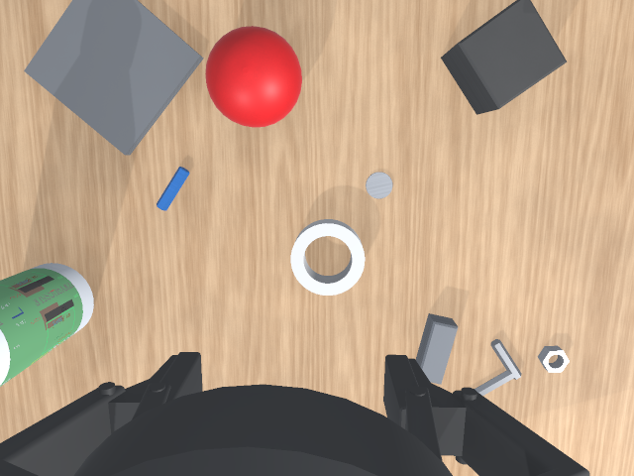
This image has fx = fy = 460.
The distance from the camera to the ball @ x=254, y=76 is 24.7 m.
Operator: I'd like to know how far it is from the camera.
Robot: 24.7 m can't be right. It looks like about 24.7 cm.
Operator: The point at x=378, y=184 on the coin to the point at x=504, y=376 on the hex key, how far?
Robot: 16.4 cm
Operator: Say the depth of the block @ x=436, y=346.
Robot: 31.2 cm
